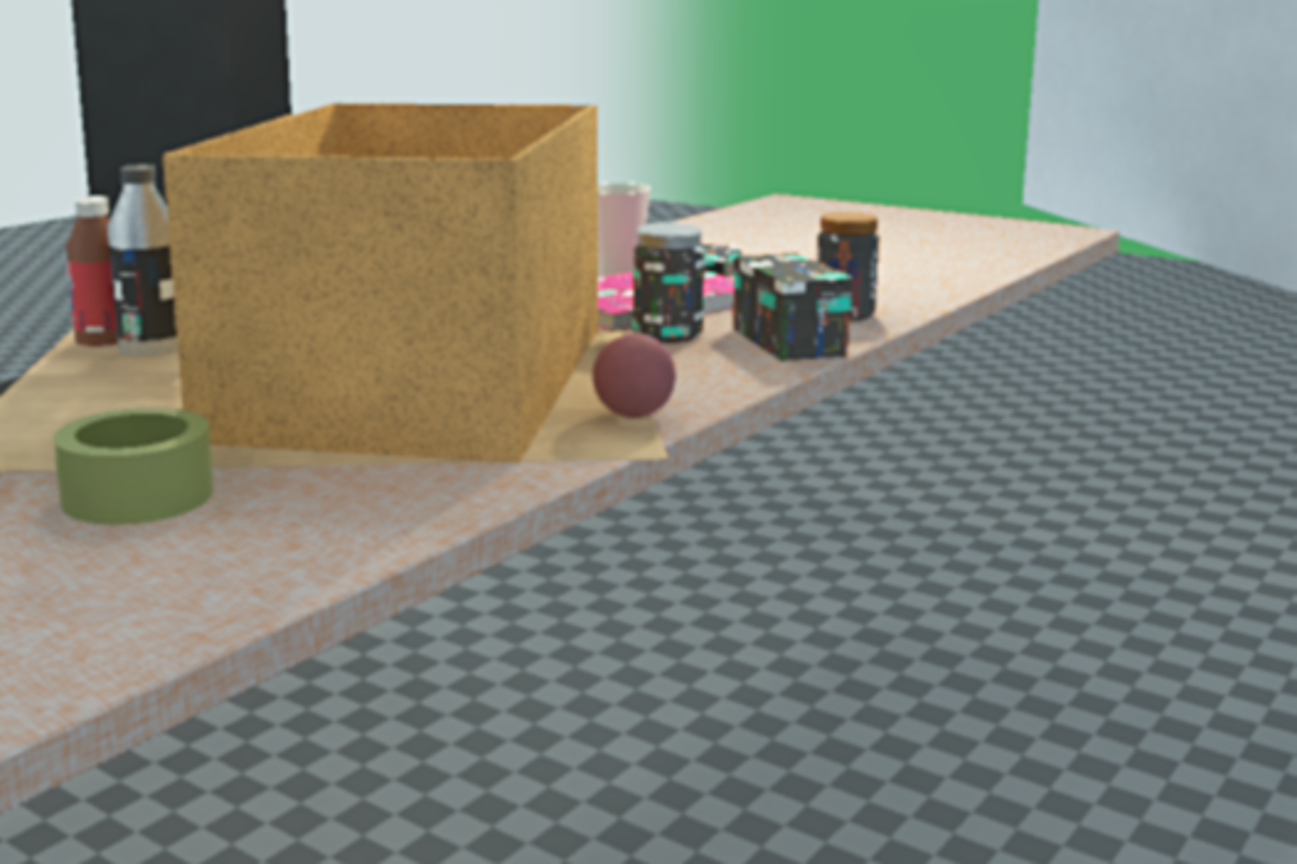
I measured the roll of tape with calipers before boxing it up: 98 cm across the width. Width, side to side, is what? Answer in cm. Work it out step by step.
98 cm can't be right, so I'll go by the picture.
Depth ≈ 96.4 cm
Edges: (58, 471), (210, 460)
Span in the image = √((210 − 58)² + (471 − 460)²) = 152 px
Focal length ≈ 1450 px
True span = depth × span in the image ÷ focal length = 96.4 × 152 ÷ 1450 = 10.1 cm
